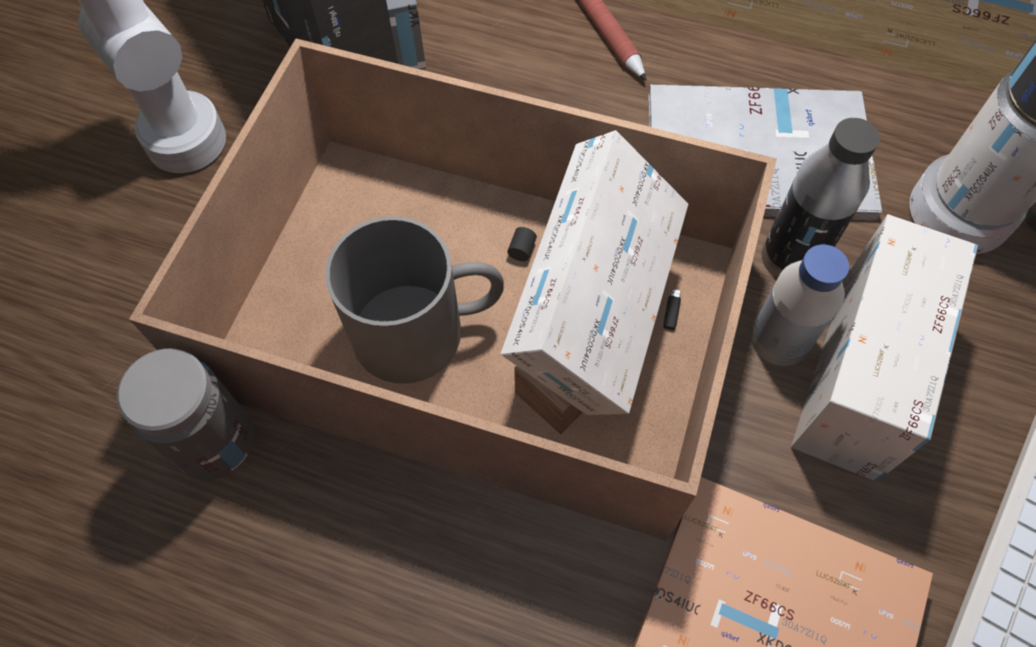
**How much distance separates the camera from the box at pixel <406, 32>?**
approx. 30.5 inches

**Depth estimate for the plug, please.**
approx. 27.2 inches

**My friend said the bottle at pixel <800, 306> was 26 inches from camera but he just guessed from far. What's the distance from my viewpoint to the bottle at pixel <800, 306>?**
approx. 23.7 inches

